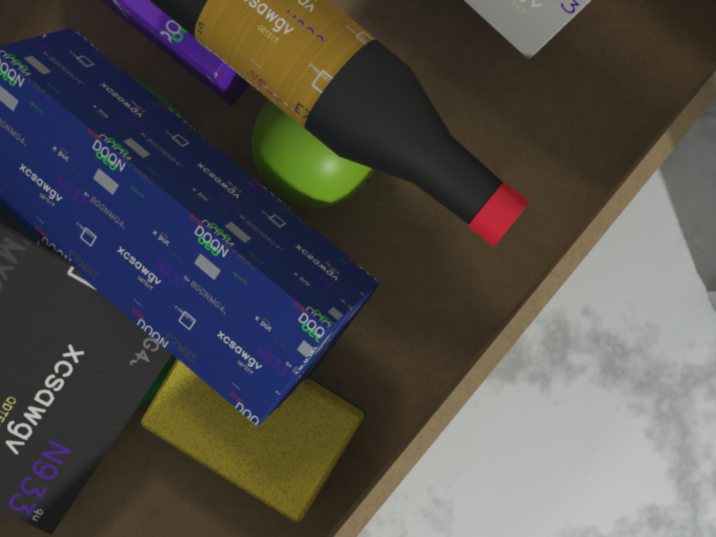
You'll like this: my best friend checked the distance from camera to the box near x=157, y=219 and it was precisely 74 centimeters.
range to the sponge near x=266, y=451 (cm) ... 80.3
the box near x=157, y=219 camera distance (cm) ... 74
